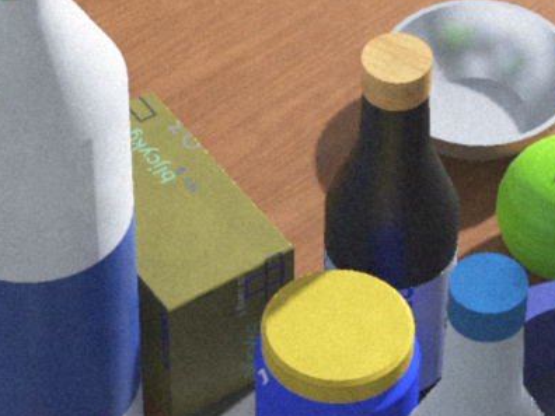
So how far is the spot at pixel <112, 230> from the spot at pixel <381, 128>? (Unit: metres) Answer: 0.12m.
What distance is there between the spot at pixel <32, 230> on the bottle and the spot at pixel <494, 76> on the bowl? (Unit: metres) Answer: 0.39m.
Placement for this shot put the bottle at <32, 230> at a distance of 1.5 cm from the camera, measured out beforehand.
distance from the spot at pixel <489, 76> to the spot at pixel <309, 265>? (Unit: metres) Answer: 0.16m.
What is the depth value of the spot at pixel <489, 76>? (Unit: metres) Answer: 1.81m.
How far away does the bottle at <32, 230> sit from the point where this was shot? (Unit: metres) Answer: I think there's been a mix-up: it looks like 1.5m, not 1.5 cm.
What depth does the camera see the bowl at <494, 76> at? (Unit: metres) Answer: 1.81m.
